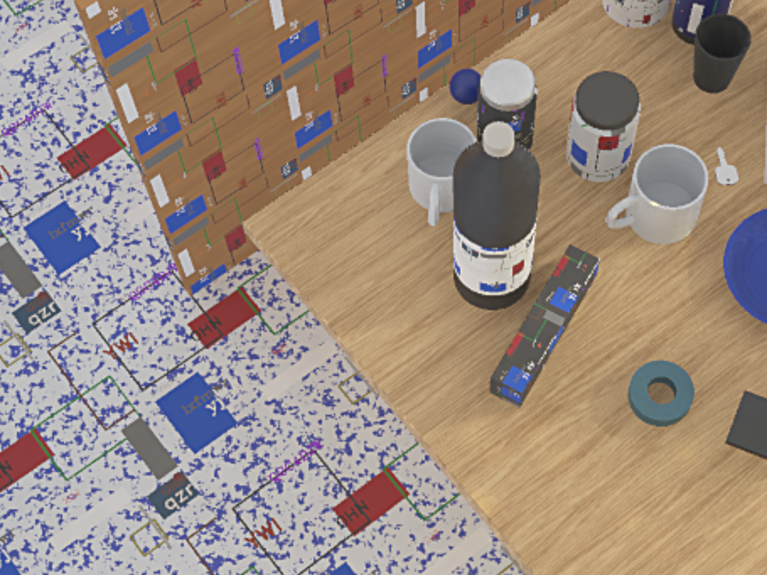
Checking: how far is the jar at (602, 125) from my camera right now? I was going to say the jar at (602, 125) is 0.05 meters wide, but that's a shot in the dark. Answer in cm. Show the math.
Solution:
True size ≈ 7.3 cm
Edges: (571, 122), (636, 130)
Apparent size = sqrt((636 - 571)^2 + (130 - 122)^2) = 65 px
Focal length ≈ 1530 px
Distance from the camera = focal length * true size / apparent size = 1530 * 7.3 / 65 = 171.8 cm
